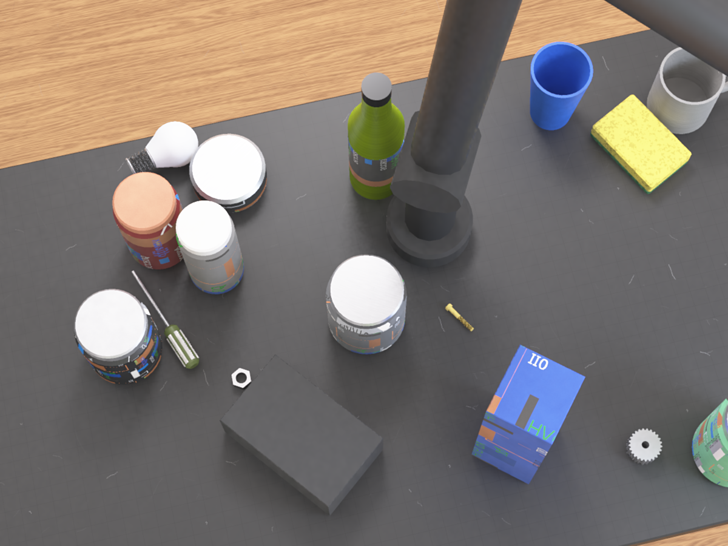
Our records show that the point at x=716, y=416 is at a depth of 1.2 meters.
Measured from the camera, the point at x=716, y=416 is 1.2 meters away.
